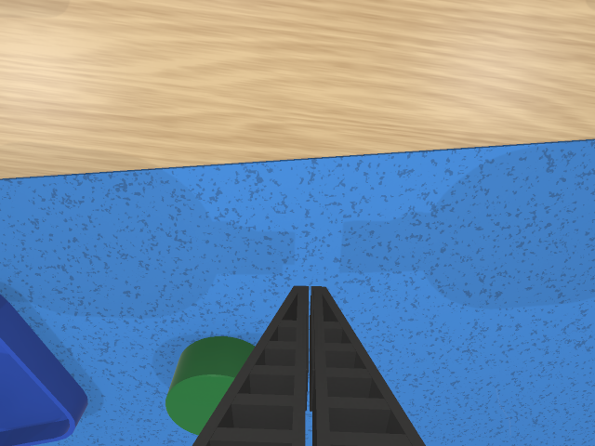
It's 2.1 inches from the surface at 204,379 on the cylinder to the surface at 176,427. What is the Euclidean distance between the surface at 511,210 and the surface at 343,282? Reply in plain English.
It comes to 1.9 inches.
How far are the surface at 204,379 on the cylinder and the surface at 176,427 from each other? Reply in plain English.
Based on your figure, 2.1 inches.
